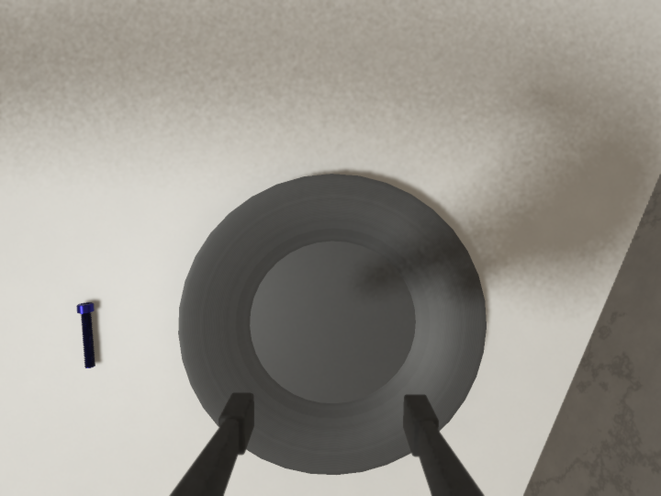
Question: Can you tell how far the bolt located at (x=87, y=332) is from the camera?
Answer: 23.5 centimetres.

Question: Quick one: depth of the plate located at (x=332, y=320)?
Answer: 24.1 centimetres.

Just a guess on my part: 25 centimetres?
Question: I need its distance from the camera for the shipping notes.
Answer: 24.1 centimetres.

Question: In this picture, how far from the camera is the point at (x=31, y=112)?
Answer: 22.8 centimetres.

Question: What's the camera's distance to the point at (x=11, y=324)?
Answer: 24 centimetres.

